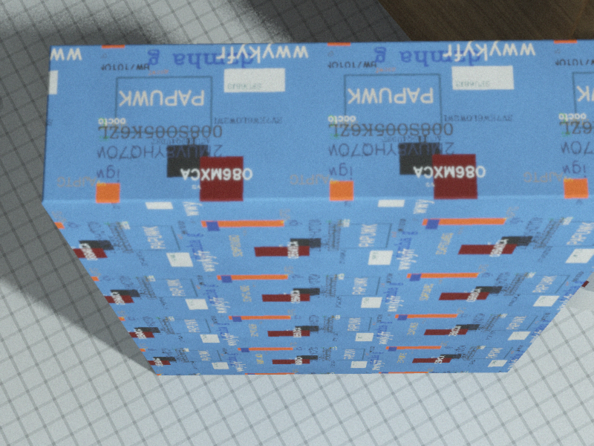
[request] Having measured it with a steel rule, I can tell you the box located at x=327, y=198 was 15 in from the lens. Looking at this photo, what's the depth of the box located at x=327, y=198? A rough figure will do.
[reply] 15 in
